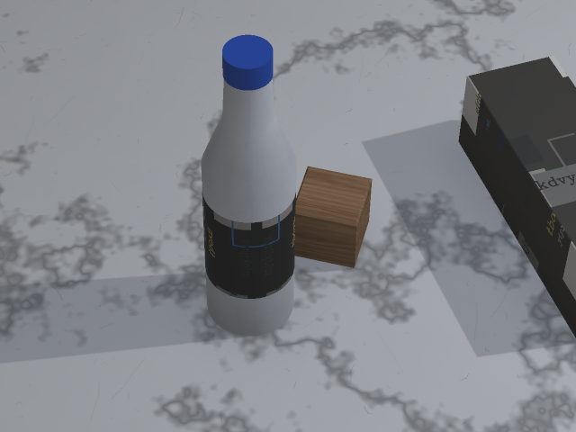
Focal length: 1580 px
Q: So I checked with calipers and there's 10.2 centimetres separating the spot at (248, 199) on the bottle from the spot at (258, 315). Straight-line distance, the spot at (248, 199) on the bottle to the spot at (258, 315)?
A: 10.2 centimetres
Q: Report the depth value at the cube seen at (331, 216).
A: approximately 96.2 centimetres
